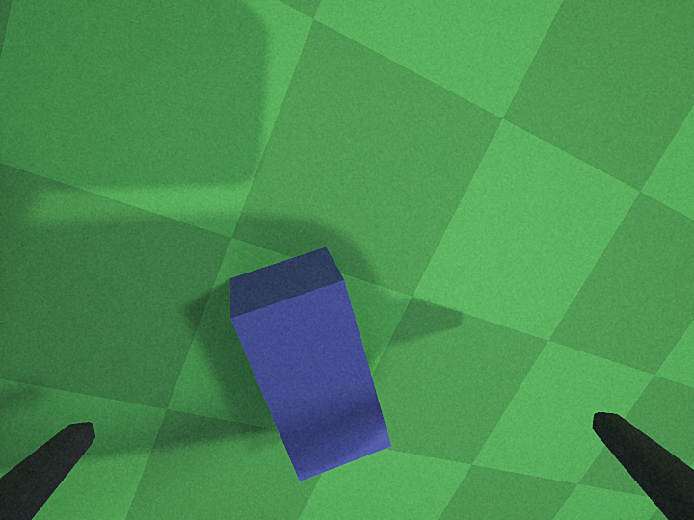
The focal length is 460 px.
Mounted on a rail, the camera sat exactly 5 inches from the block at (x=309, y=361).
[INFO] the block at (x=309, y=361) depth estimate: 5 inches
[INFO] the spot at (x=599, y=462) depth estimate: 8 inches
